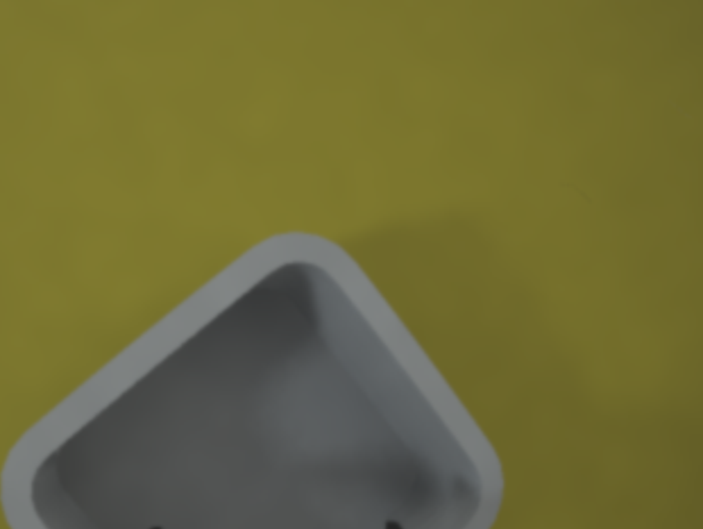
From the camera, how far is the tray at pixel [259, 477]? approximately 13.8 cm
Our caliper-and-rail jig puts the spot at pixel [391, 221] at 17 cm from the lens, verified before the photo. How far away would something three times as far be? 51 cm
